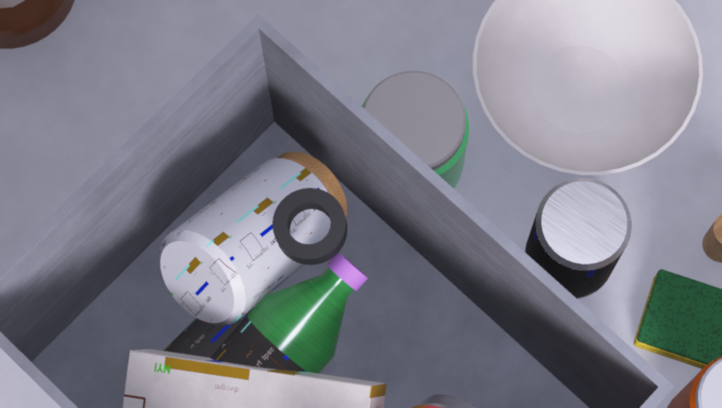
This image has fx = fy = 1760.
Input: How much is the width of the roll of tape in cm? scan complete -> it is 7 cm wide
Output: Edge to edge, the roll of tape spans 7 cm.
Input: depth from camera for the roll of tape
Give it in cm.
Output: The distance between the lens and the roll of tape is 170 cm.
